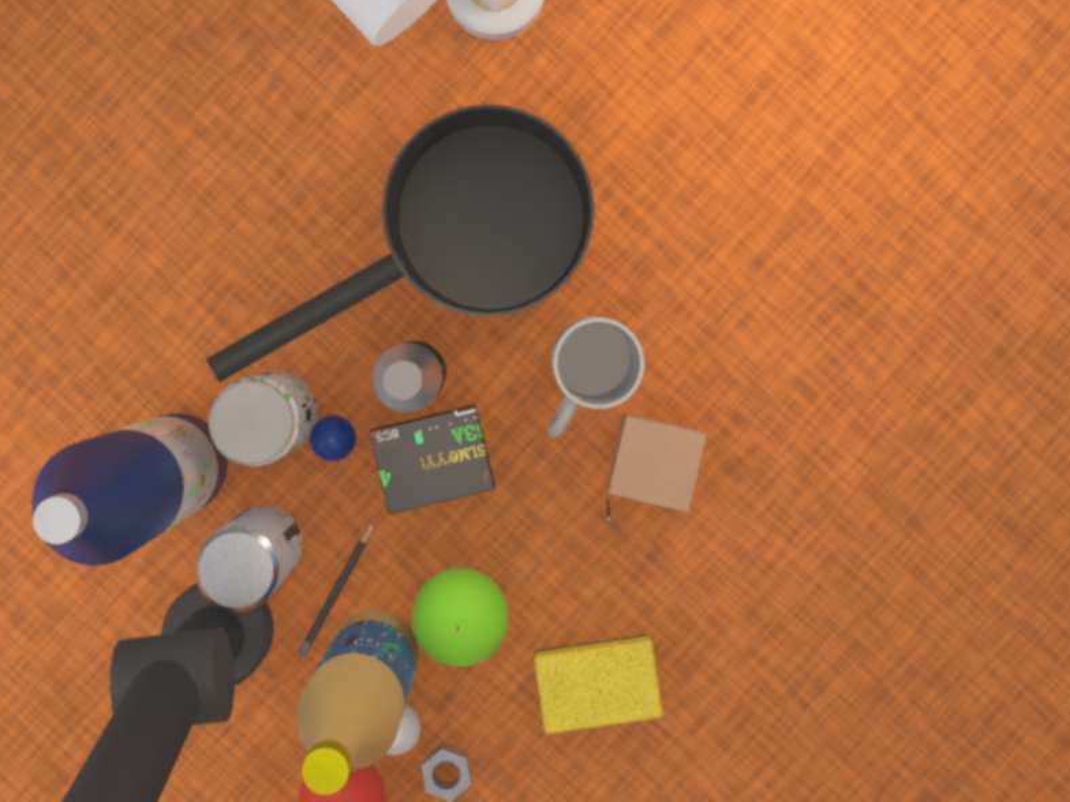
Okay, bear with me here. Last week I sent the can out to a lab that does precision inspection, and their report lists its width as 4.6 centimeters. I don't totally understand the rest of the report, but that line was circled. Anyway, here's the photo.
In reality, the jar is 5.1 centimeters wide.
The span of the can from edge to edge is 4.6 centimeters.
